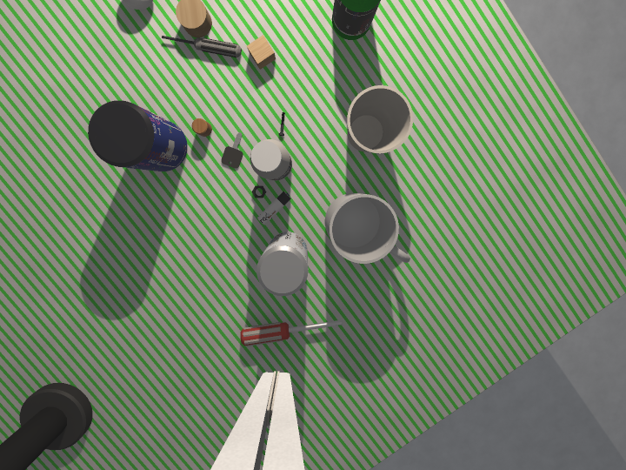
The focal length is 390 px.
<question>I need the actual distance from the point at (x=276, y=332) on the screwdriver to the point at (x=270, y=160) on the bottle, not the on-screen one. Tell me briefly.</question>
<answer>Roughly 9.6 inches in a straight line.</answer>
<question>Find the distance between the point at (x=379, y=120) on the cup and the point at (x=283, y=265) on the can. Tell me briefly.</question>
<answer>Straight line: 9.4 inches.</answer>
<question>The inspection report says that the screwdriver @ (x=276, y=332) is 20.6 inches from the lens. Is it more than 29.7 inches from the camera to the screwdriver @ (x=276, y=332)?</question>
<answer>No.</answer>
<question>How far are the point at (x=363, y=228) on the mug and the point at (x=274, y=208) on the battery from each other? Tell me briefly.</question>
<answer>4.8 inches</answer>
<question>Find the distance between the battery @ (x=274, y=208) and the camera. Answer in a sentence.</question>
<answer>The camera is 20.2 inches from the battery @ (x=274, y=208).</answer>
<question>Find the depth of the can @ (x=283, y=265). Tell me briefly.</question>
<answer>Depth: 15.7 inches.</answer>
